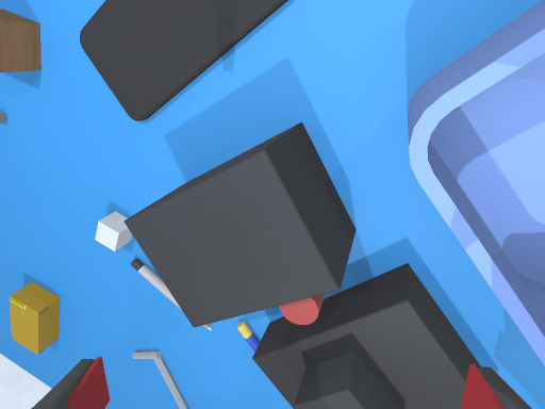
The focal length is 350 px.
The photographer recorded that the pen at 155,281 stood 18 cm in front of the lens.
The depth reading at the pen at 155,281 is 18 cm.
